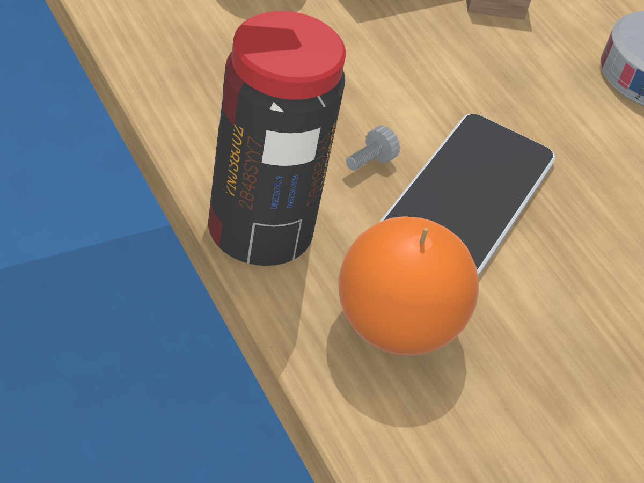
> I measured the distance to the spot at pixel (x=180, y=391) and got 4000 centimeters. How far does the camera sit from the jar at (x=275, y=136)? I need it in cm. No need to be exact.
61 centimeters.
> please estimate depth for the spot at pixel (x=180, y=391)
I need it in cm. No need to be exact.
About 165 centimeters, going by the photo. Is 4000 centimeters a typo?
